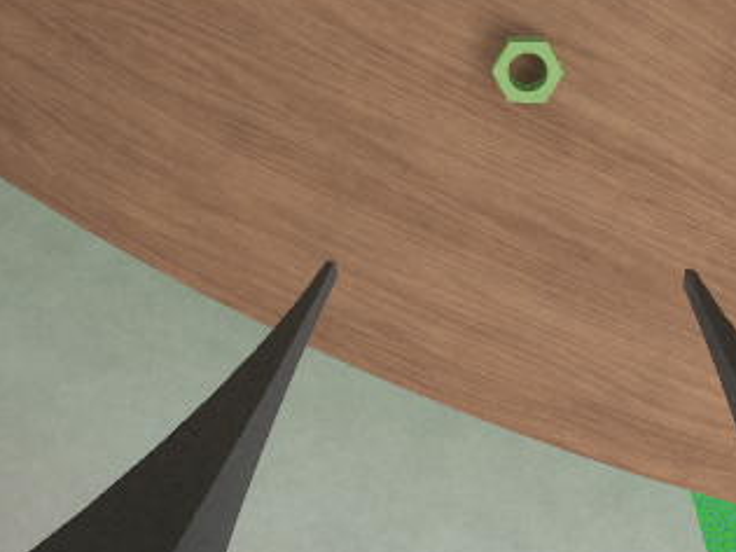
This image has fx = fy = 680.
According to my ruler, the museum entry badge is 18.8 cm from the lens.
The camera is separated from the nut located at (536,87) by 39.8 cm.
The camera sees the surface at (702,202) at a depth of 43 cm.
